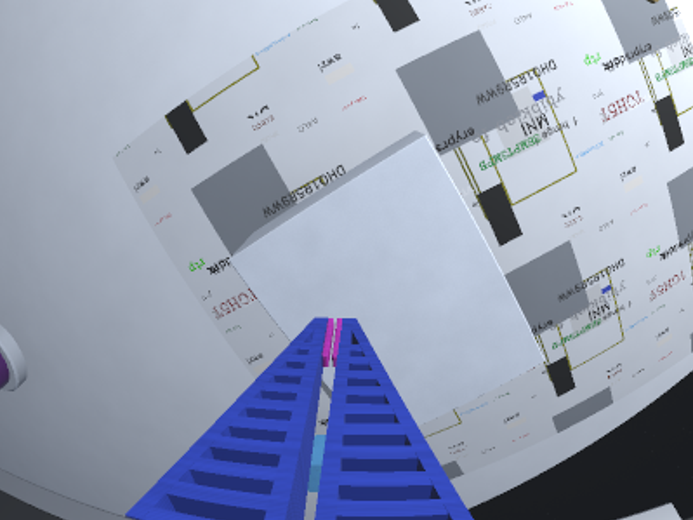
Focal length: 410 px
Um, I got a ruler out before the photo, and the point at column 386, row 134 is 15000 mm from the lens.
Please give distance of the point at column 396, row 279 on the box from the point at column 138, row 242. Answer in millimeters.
209 mm
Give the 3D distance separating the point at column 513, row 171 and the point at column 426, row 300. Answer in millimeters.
112 mm
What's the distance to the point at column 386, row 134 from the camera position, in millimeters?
Roughly 262 mm. The 15000 mm figure must have the wrong number or unit.
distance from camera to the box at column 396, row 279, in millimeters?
235 mm
